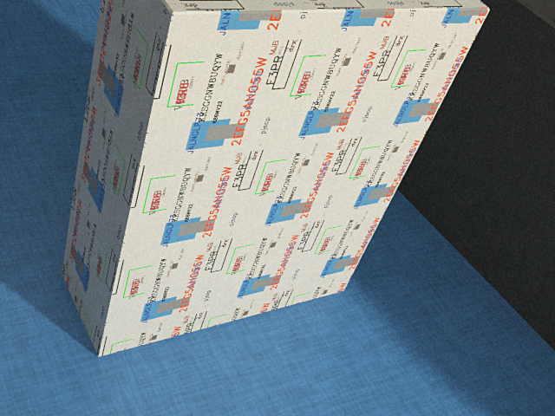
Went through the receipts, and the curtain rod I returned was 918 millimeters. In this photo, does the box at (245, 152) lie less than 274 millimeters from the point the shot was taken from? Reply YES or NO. NO.
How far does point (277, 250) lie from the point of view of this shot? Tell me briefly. 404 millimeters or so.
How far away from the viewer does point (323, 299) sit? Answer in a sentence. Its depth is about 468 millimeters.
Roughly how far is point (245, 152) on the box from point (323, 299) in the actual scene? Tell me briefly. Just about 163 millimeters.
